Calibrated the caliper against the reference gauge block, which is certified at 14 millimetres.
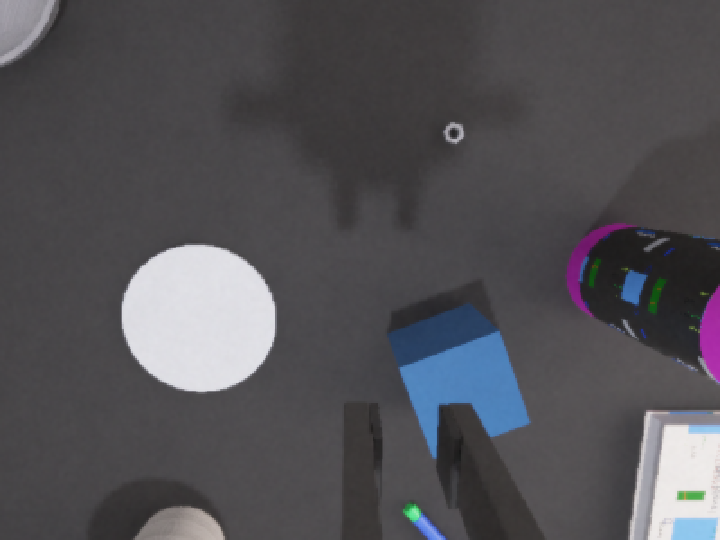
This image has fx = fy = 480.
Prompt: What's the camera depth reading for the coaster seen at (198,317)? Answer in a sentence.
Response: Relative to the camera, the coaster seen at (198,317) sits at a depth of 278 millimetres.

